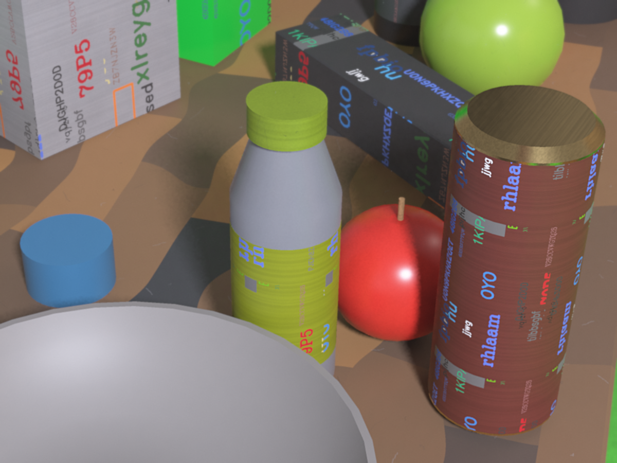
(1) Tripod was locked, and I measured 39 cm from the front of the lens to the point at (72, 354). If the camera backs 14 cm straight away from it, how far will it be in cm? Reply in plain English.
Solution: That comes to 53 cm.
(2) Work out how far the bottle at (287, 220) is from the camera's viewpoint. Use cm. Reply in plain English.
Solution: It's 36.4 cm away.
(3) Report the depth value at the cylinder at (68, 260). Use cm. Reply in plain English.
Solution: 43.7 cm from the camera.
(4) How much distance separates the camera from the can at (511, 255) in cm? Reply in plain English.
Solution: The camera is 34.9 cm from the can at (511, 255).
